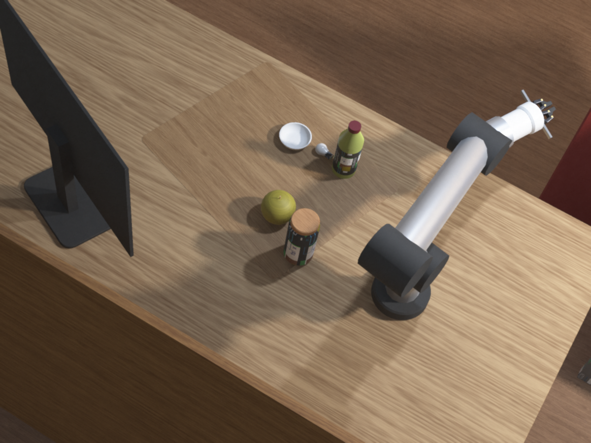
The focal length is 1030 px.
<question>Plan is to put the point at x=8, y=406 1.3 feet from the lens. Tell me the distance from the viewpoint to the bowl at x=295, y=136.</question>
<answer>8.5 feet.</answer>
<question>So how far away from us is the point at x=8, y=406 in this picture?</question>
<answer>10 feet.</answer>
